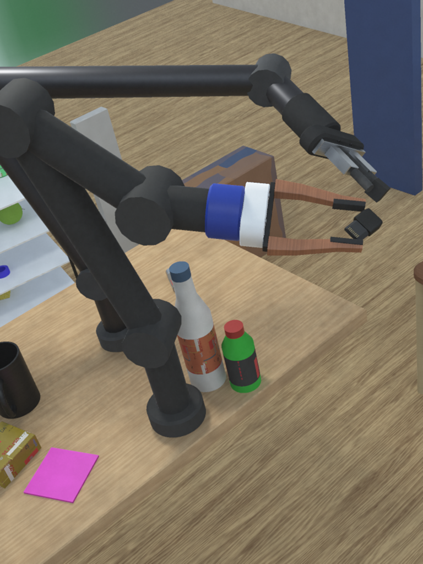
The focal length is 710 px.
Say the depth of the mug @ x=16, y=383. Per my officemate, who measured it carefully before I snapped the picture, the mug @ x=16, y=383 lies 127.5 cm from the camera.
127.5 cm
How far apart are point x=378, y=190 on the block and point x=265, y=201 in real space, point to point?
roughly 25.8 cm
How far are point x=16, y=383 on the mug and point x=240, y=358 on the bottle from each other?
roughly 41 cm
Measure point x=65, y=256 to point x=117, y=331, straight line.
roughly 129.3 cm
